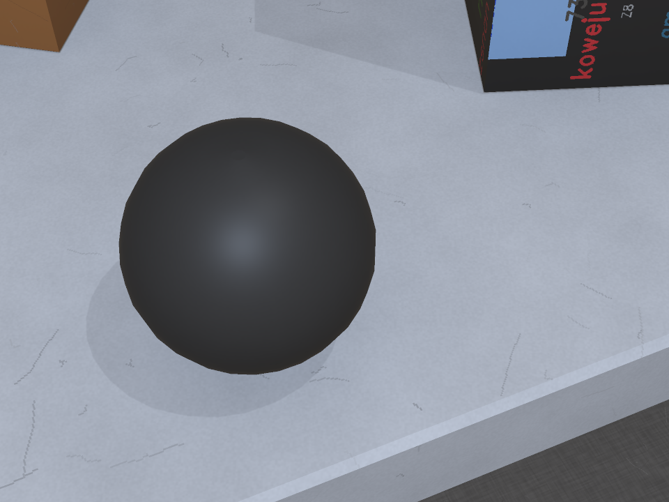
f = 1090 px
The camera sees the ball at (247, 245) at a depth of 20 cm.
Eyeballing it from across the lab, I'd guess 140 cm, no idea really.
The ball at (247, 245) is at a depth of 20 cm.
